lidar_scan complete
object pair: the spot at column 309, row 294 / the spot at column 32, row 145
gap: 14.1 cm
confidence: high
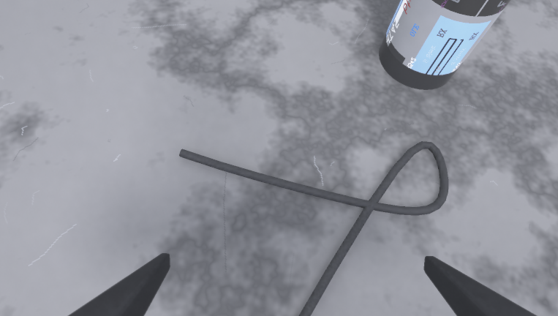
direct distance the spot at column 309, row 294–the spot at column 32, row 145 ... 14.1 cm
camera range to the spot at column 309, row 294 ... 14.8 cm
